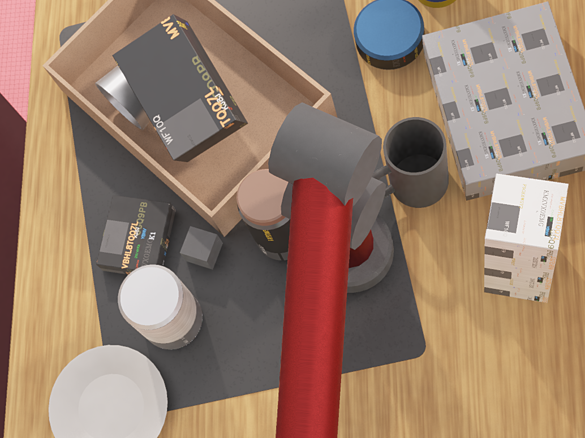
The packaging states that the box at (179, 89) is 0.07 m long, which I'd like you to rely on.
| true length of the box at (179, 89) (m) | 0.07 |
